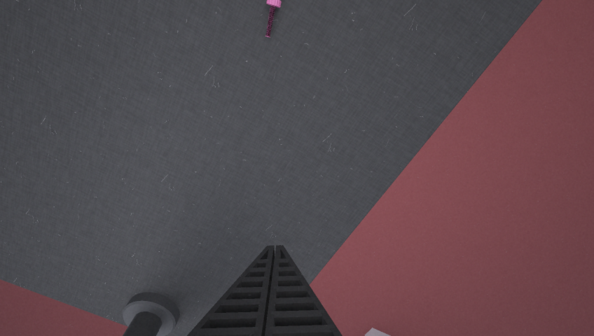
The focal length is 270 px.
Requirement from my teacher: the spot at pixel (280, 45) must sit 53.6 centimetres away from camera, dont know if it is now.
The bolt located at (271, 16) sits 28.1 centimetres from the camera.
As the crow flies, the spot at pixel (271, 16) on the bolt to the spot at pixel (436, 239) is 161 centimetres.
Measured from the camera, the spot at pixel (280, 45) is 30 centimetres away.
